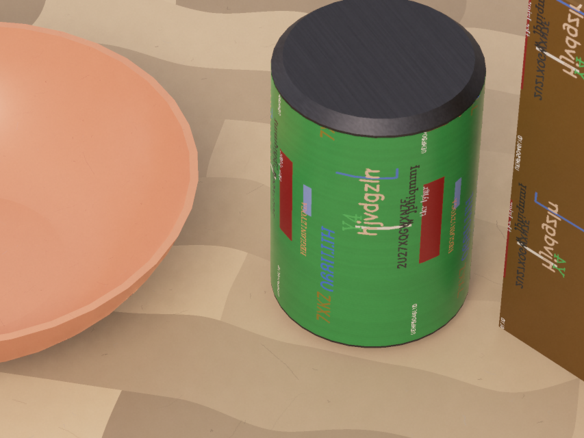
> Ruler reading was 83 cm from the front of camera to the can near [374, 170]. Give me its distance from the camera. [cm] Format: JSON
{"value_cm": 83}
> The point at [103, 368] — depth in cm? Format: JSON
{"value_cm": 88.7}
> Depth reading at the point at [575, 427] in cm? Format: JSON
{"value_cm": 86.8}
